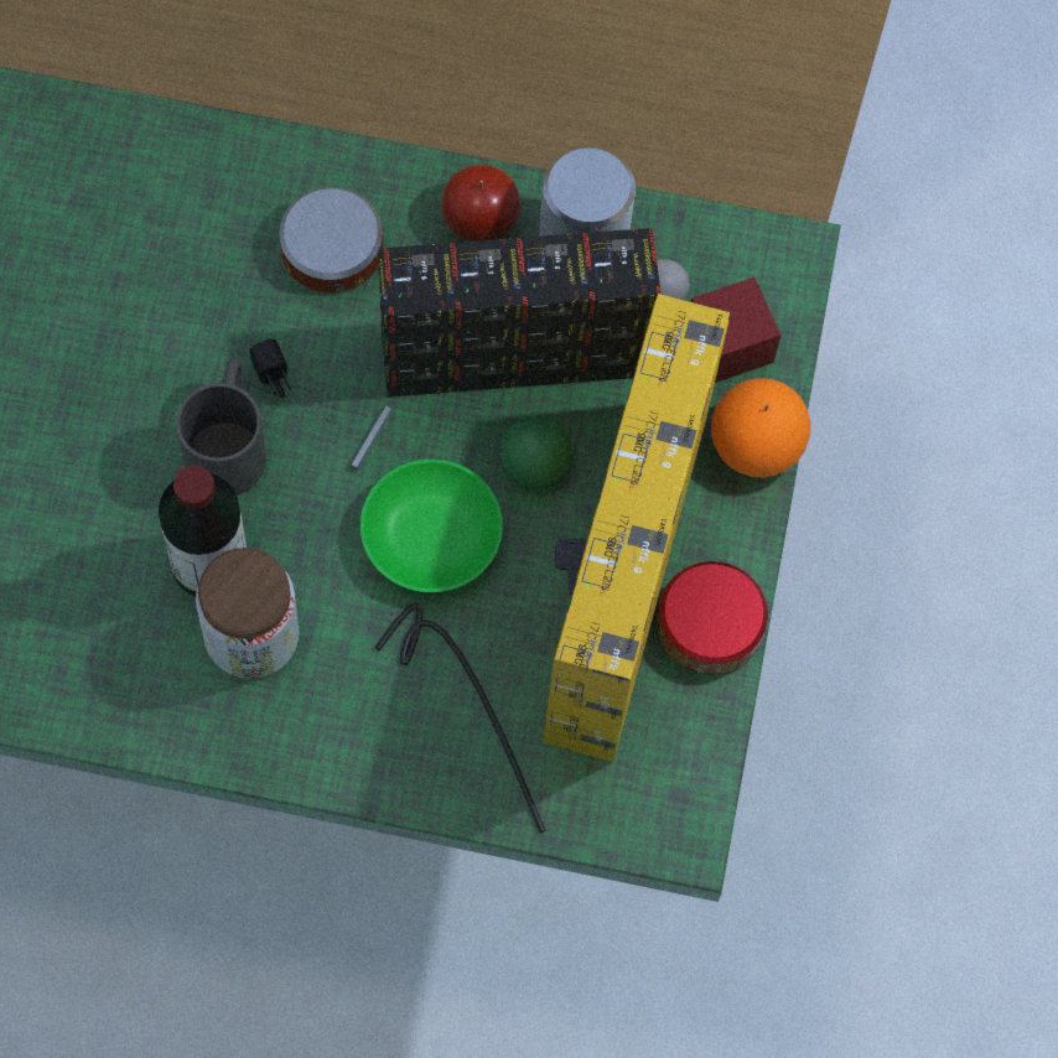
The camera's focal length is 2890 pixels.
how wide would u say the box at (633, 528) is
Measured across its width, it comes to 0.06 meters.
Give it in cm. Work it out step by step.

Real span ≈ 6.0 cm (as stated)
Answer: 6.0 cm
